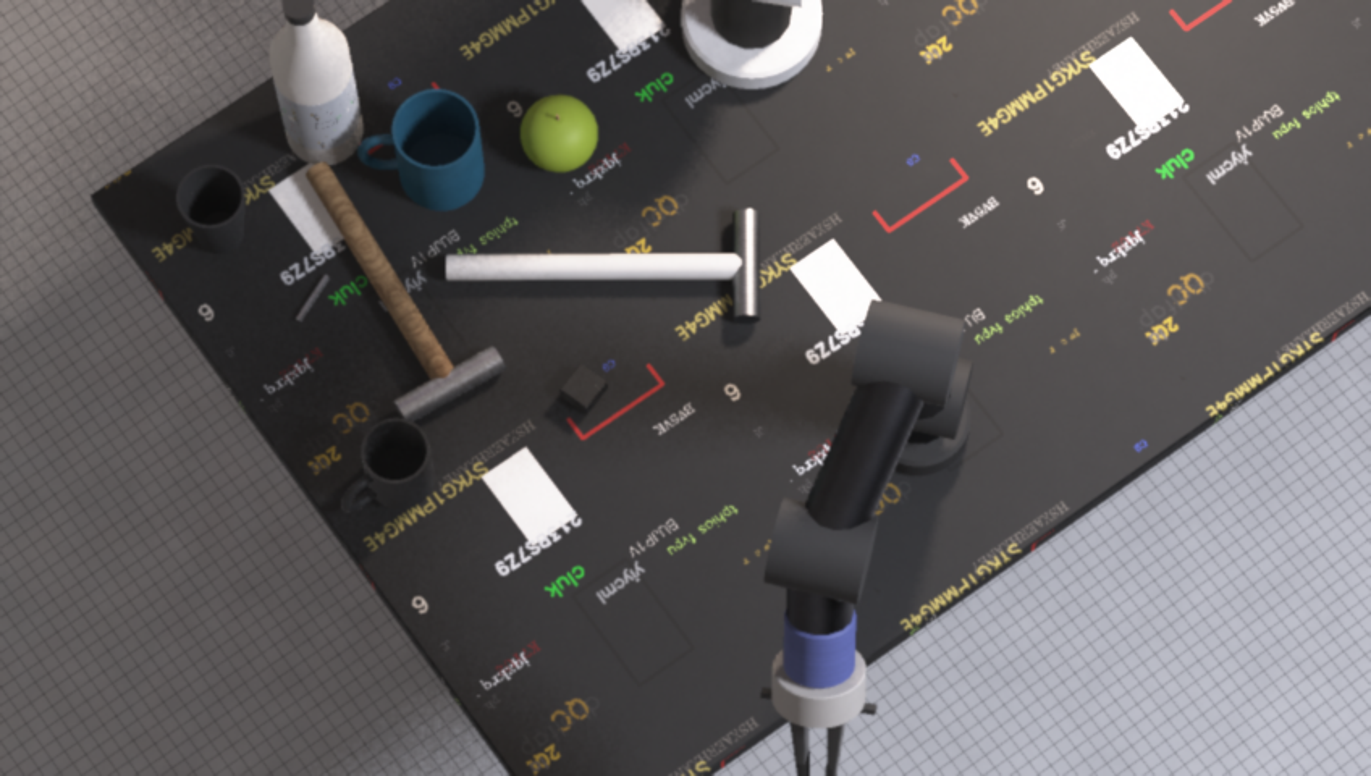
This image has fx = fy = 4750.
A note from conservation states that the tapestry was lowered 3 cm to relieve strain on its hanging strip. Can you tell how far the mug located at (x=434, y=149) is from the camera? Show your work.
Real span ~ 10.6 cm
Endpoints: (395, 116), (481, 182)
Span in the image = sqrt((481 - 395)**2 + (182 - 116)**2) = 108 px
Depth = focal length * real span / span in the image = 4750 * 10.6 / 108 = 466.2 cm
